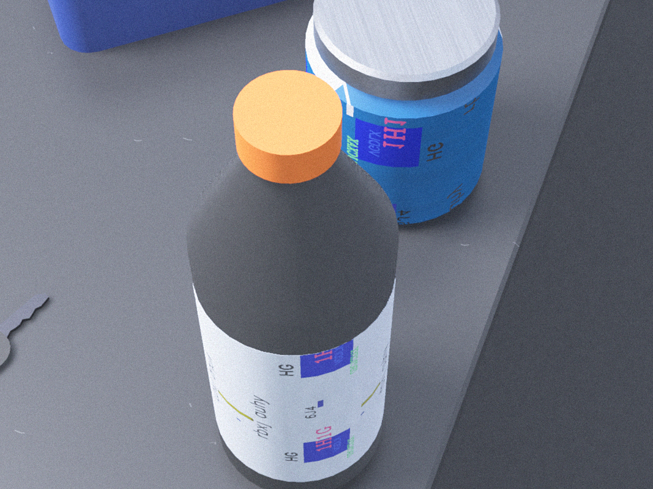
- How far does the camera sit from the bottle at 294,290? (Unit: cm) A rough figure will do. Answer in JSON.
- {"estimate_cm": 37}
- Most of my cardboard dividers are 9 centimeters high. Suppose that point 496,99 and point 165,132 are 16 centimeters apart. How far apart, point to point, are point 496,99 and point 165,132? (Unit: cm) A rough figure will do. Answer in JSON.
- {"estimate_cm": 16}
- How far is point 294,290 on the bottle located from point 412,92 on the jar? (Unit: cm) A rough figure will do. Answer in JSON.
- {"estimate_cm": 14}
